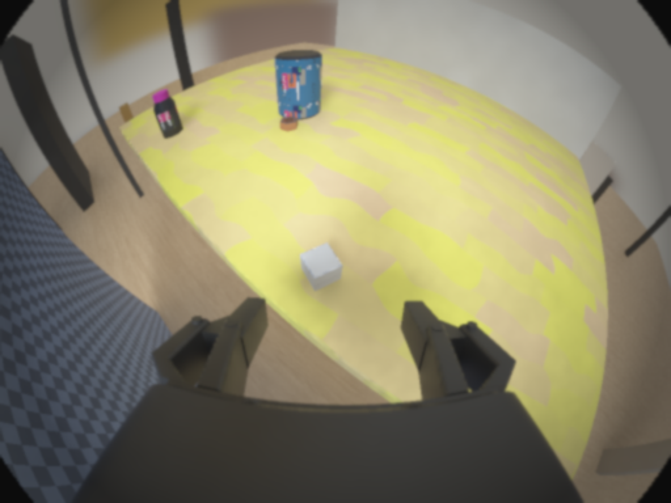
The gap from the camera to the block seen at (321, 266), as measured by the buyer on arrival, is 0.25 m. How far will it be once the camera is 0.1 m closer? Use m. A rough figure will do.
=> 0.15
